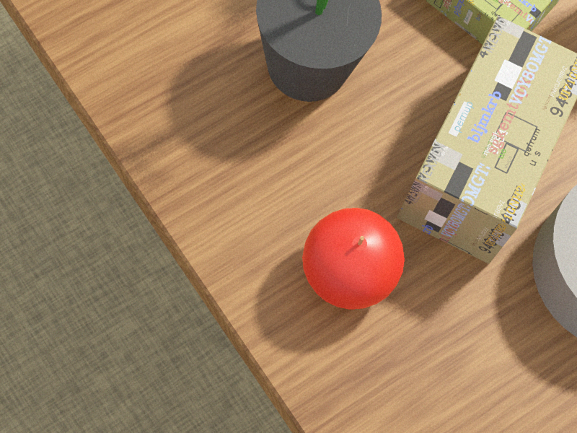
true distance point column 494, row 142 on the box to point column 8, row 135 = 0.89 m.
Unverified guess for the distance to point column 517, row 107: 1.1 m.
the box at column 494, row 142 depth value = 0.75 m.
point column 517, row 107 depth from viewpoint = 0.76 m.
